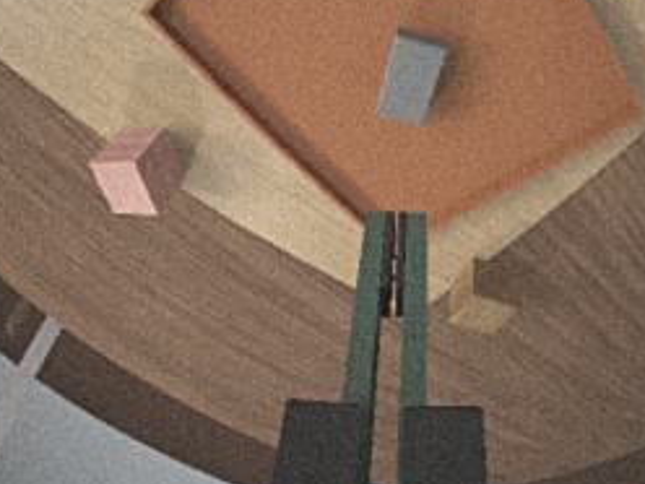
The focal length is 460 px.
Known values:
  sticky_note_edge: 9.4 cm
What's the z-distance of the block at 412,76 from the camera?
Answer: Roughly 20.7 cm.
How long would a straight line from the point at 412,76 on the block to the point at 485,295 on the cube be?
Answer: About 15.5 cm apart.
